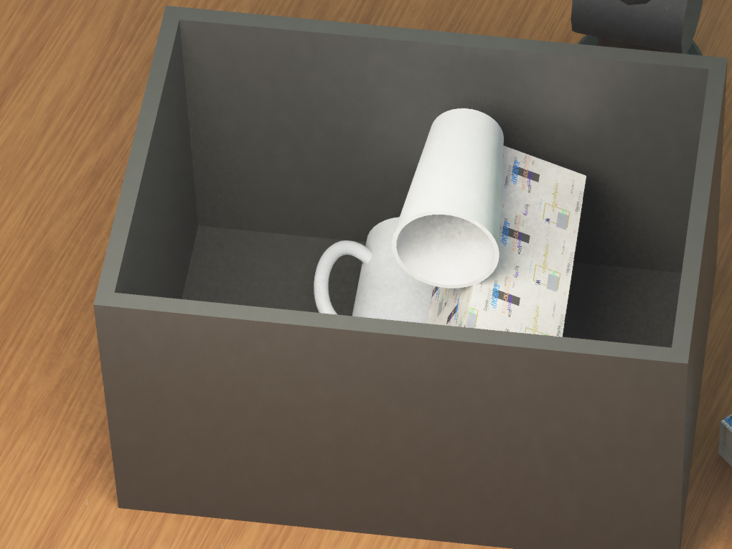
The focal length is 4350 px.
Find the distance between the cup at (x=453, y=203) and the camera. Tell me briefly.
The cup at (x=453, y=203) has a depth from the camera of 2.83 meters.

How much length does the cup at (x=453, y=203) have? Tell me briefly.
The true length of the cup at (x=453, y=203), not its pixel size, is 0.12 meters.

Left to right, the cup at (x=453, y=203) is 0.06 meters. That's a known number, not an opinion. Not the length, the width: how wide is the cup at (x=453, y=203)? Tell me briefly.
The width across the cup at (x=453, y=203) works out to 0.06 meters.

